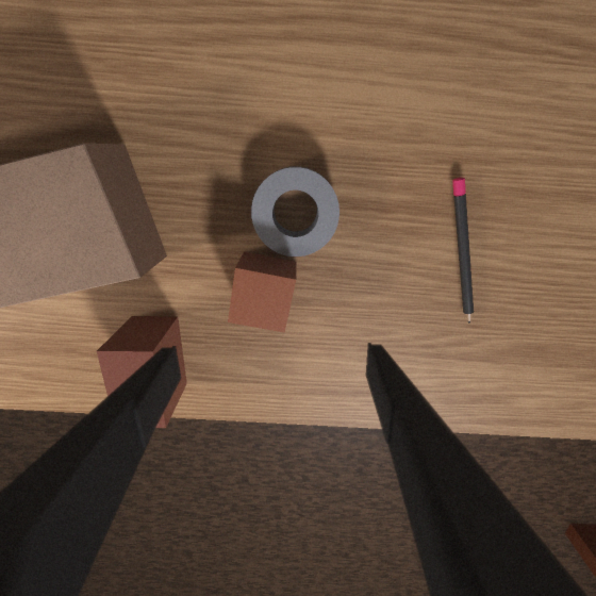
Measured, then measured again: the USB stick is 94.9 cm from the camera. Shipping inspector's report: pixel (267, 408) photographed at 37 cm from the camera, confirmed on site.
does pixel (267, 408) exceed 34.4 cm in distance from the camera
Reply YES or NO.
YES
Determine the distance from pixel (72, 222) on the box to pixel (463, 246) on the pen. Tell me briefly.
29.8 cm
